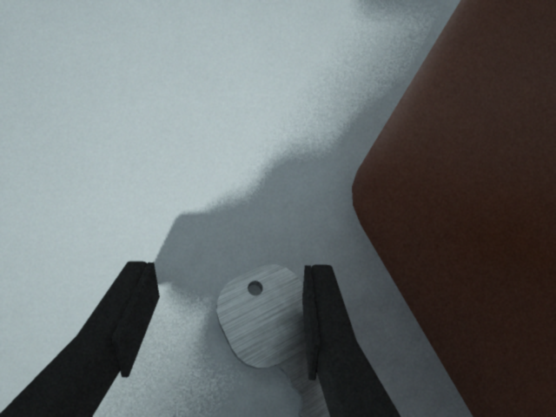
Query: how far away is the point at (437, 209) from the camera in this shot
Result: 86 mm.
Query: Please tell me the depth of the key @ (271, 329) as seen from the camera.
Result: 95 mm.
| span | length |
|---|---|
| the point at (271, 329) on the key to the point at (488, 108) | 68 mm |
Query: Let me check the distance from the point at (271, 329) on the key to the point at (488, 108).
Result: 68 mm.
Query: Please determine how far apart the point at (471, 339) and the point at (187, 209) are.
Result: 81 mm.
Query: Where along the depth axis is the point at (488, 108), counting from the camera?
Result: 67 mm.
